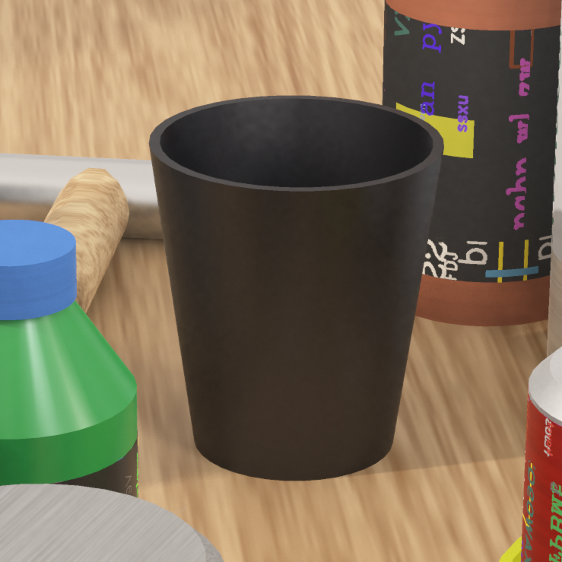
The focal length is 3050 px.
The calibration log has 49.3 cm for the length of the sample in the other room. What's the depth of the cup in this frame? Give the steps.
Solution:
Physical span ≈ 11.4 cm
Edges: (284, 480), (298, 95)
Apparent span = √((298 − 284)² + (480 − 95)²) = 385 px
Depth = focal length × physical span / apparent span = 3050 × 11.4 / 385 = 90.3 cm
